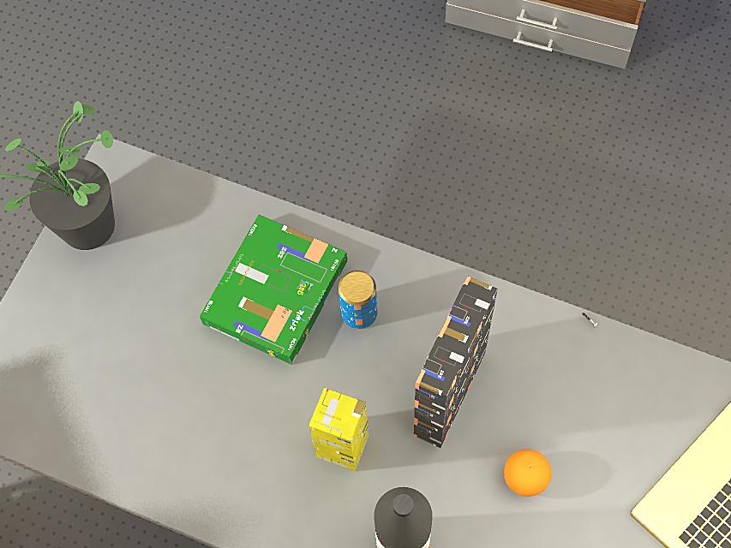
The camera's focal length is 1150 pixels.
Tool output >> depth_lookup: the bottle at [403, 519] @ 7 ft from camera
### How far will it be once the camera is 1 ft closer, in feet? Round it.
It works out to 6 ft.

